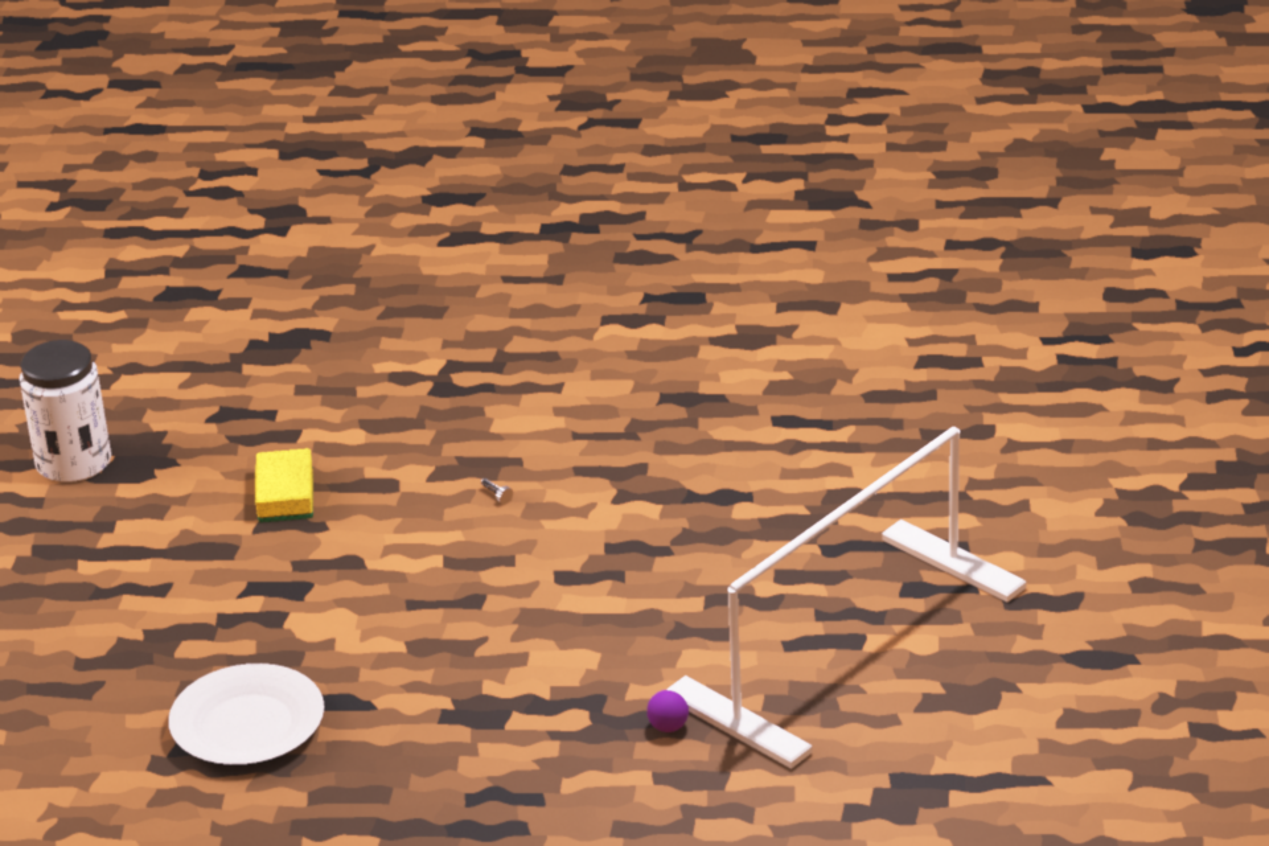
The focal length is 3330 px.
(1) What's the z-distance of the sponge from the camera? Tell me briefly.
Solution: Roughly 345 centimeters.
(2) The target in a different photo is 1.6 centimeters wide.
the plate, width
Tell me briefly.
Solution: Close to 15 centimeters.
